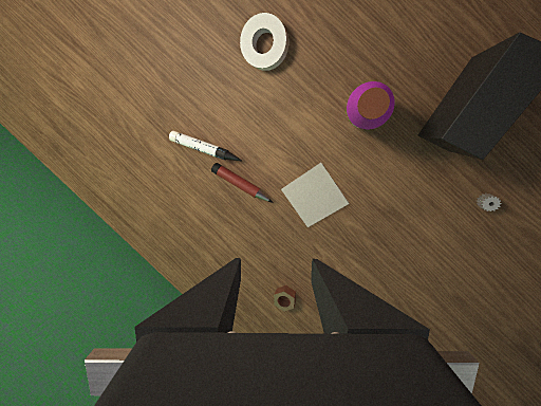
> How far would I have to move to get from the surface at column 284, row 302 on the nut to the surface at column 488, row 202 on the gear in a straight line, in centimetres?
36.2
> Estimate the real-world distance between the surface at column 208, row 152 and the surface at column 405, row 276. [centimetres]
39
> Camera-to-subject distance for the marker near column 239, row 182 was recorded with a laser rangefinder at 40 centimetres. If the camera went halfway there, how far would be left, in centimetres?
20
